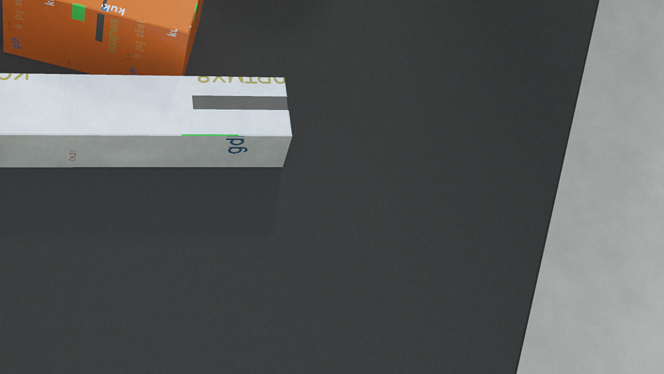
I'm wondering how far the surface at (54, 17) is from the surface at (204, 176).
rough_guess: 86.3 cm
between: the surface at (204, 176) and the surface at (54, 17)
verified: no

roughly 14 cm

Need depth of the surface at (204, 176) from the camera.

roughly 86.6 cm

